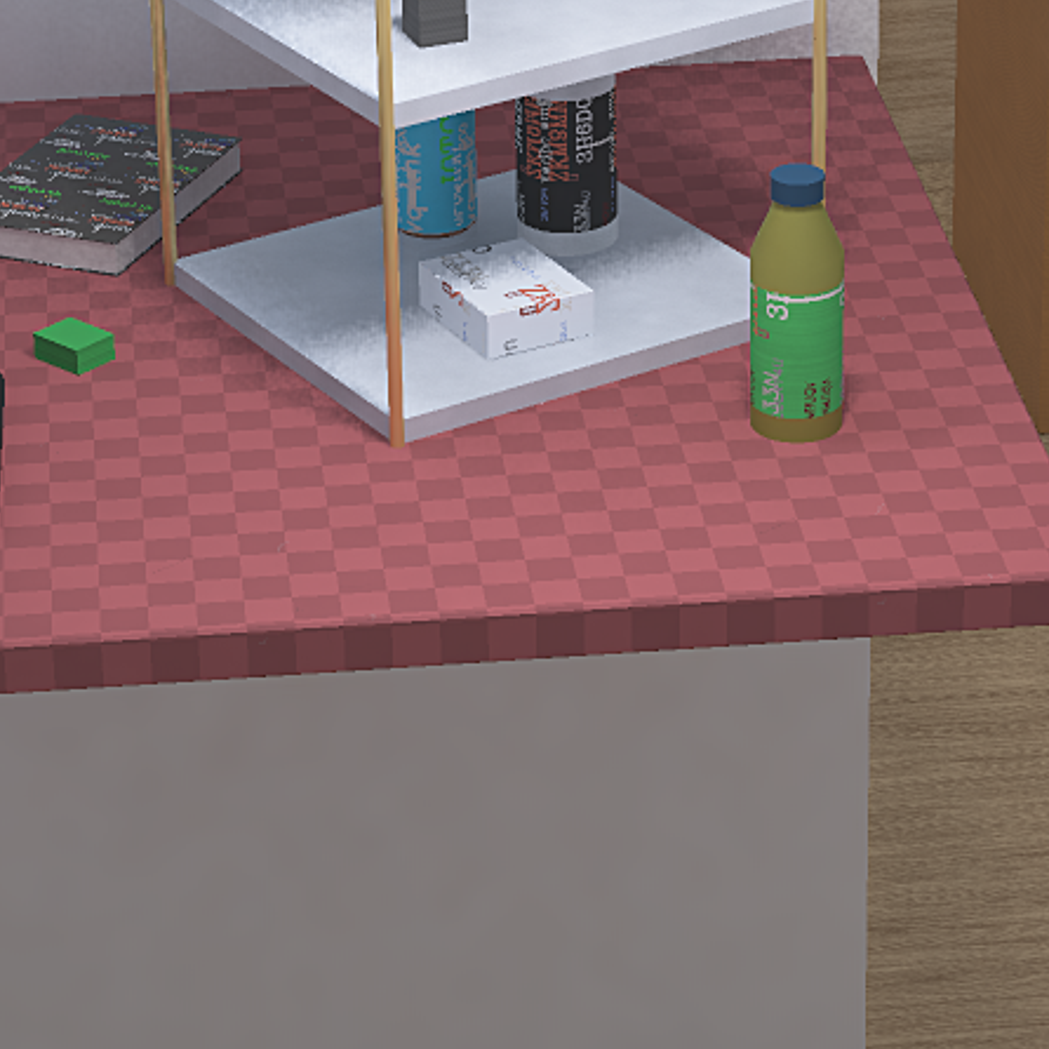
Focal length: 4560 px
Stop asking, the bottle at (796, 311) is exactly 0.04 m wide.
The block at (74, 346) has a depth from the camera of 2.09 m.
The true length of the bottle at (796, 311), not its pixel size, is 0.13 m.
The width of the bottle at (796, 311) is 0.04 m.
